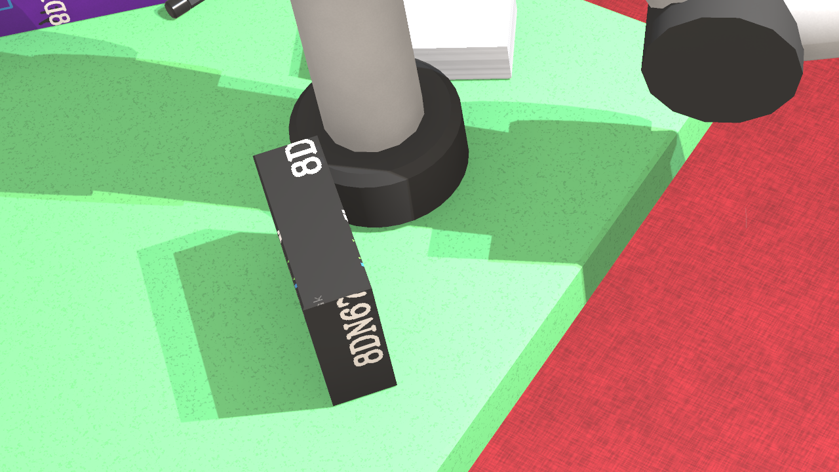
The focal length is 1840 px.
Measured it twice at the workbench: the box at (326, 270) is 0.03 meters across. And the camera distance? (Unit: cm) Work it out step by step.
Actual size ~ 3.0 cm (from the question)
Endpoints: (292, 281), (360, 259)
Size in pixels = sqrt((360 - 292)**2 + (281 - 259)**2) = 71 px
Distance = focal length * actual size / size in pixels = 1840 * 3.0 / 71 = 77.7 cm
